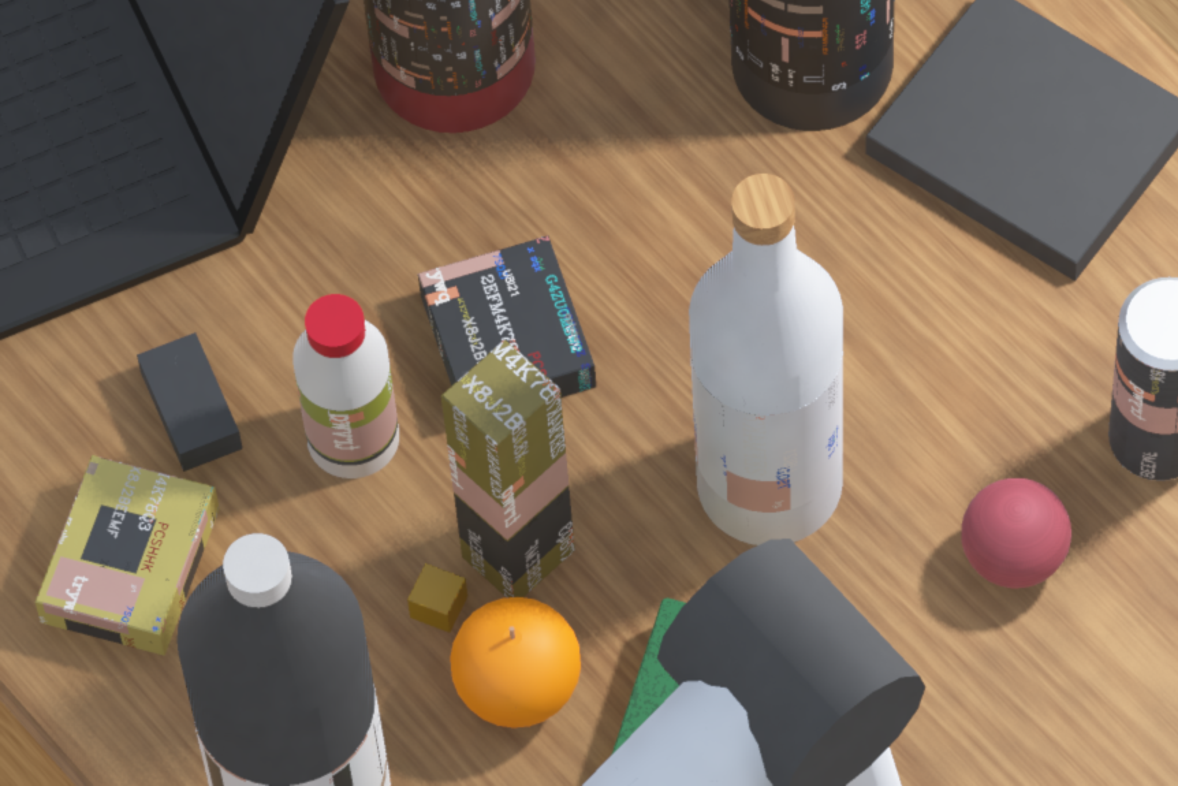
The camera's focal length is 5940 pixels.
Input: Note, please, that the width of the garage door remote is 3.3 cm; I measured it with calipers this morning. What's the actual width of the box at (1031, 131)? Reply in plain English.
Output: The width across the box at (1031, 131) works out to 14 cm.
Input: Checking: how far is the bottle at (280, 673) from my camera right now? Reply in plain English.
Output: The camera is separated from the bottle at (280, 673) by 276 cm.
